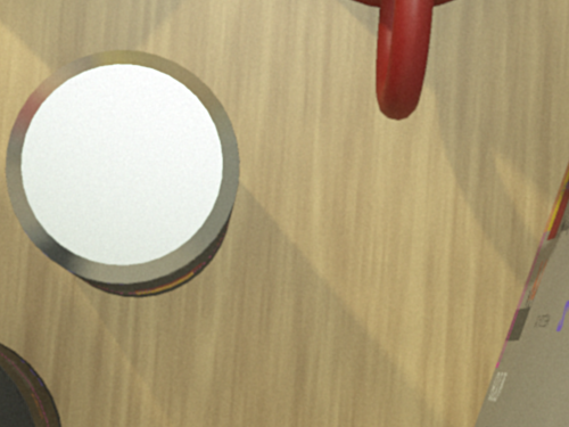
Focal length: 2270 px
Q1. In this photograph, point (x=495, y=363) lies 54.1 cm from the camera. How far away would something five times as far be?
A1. 270.5 cm

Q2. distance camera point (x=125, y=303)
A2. about 53.8 cm

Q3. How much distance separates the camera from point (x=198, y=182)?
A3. about 42.8 cm

